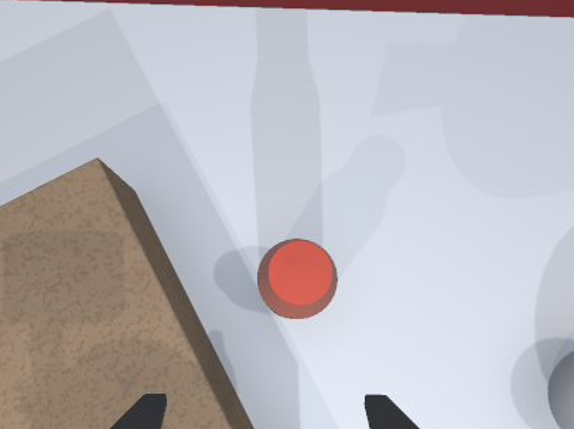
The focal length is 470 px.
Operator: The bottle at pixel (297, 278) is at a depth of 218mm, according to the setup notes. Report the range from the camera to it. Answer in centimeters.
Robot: The stated value is 21.8 centimetres.
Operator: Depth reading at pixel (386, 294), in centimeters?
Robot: It's 32.3 centimetres away.
